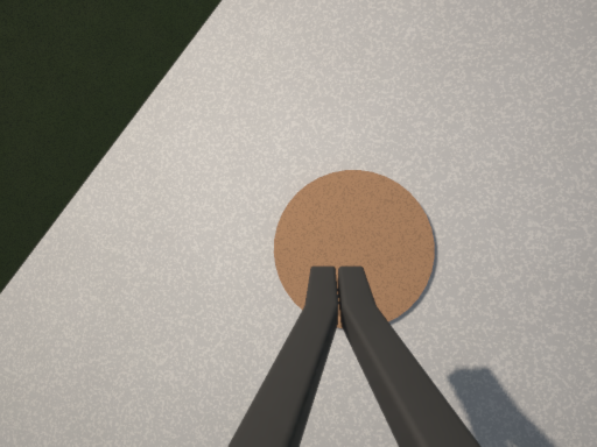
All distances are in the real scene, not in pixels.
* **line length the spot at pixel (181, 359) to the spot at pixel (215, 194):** 5 inches
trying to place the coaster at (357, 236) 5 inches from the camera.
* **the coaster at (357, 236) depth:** 9 inches
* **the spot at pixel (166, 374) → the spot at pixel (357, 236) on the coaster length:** 6 inches
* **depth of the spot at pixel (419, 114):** 9 inches
